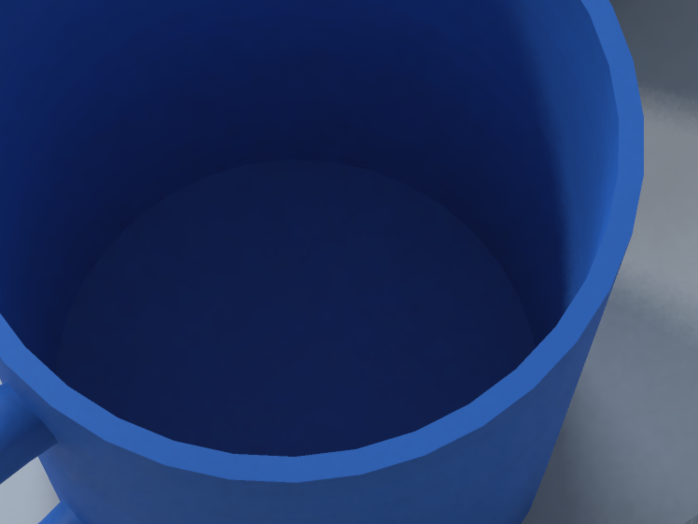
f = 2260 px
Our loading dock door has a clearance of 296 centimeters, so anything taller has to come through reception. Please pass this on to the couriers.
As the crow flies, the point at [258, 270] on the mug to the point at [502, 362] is 4.3 centimeters.
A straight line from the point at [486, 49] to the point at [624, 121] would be 5 centimeters long.
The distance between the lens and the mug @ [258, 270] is 37.7 centimeters.
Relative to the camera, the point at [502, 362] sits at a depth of 37.2 centimeters.
